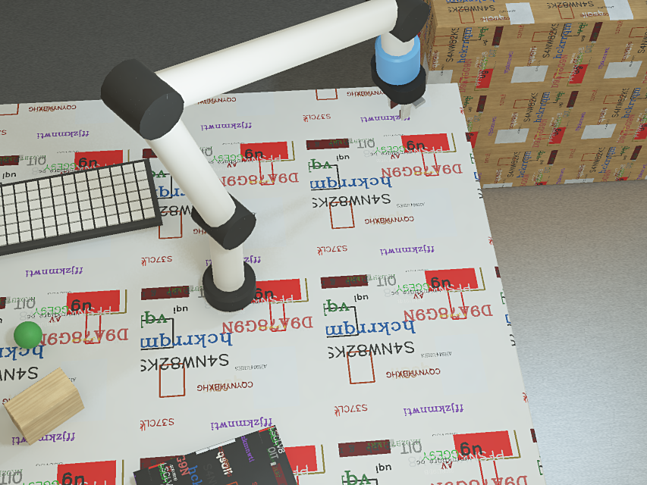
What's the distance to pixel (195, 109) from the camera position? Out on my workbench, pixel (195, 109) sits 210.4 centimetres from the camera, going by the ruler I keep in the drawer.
210.4 centimetres.

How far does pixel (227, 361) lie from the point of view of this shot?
178.3 centimetres.

